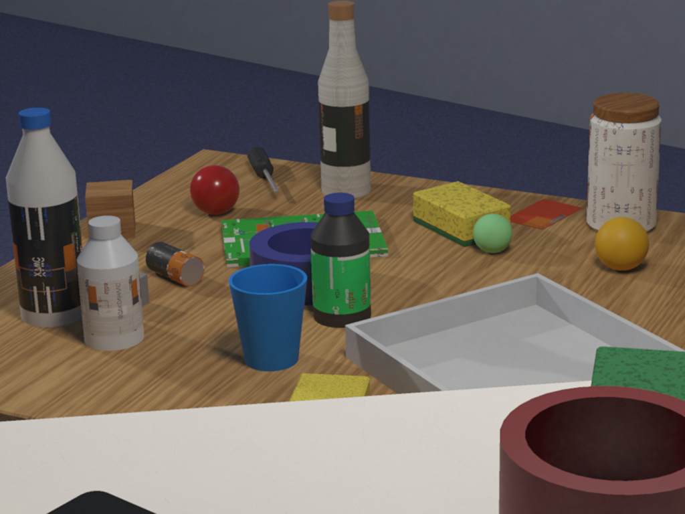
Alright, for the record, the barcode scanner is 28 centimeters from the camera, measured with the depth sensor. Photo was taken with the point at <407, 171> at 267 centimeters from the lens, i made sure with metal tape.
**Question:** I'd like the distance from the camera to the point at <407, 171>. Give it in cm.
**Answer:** It's 267 centimeters away.

